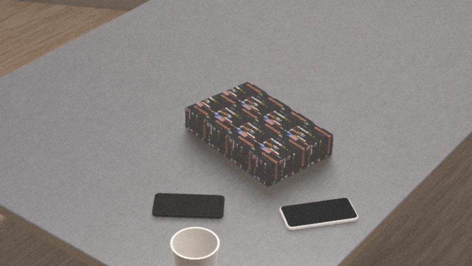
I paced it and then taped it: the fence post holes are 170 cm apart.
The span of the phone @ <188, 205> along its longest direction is 14 cm.
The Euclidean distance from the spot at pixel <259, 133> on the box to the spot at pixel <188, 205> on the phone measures 25 cm.
